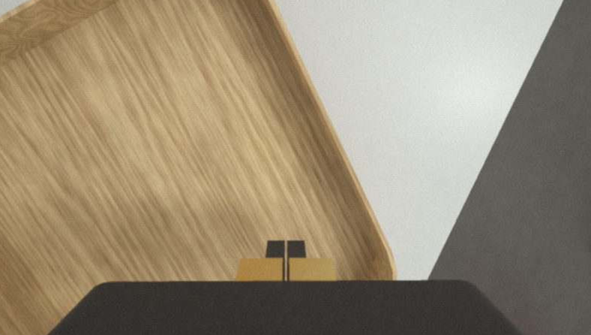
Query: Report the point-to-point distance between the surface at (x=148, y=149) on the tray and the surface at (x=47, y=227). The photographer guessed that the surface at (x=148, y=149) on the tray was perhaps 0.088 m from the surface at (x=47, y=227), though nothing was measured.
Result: Somewhere around 0.107 m.
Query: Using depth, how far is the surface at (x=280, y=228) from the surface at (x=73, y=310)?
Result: Roughly 0.171 m.
